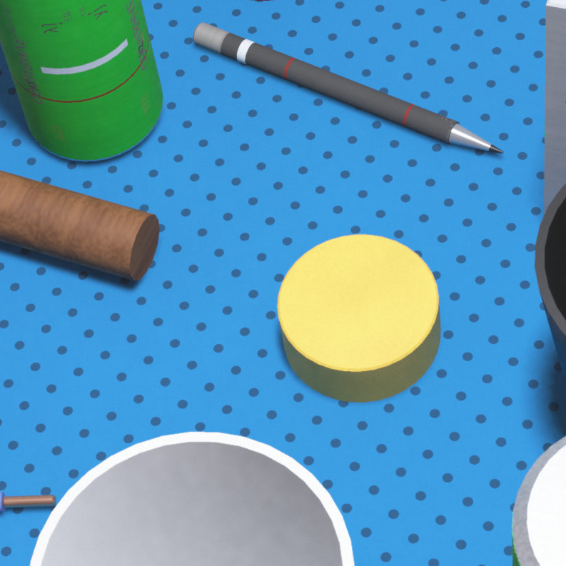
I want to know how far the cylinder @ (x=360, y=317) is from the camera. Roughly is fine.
29 in.
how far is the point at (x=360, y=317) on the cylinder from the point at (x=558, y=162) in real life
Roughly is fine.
3 in.
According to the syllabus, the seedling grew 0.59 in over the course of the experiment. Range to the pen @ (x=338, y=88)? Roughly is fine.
32 in.
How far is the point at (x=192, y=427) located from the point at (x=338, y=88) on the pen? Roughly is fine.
6 in.
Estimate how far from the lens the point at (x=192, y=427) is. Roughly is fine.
29 in.
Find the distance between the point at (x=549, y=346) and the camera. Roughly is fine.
29 in.
